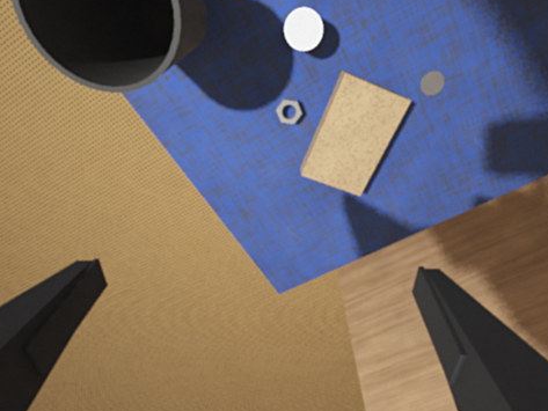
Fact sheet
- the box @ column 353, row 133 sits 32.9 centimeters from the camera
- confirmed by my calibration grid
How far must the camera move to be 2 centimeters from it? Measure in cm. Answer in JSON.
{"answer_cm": 30.9}

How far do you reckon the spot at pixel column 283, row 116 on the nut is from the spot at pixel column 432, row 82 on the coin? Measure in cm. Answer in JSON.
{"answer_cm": 15.6}

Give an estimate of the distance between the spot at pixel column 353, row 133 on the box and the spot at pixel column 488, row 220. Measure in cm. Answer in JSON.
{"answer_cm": 66.1}

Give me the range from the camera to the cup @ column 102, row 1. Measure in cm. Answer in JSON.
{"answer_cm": 25.4}

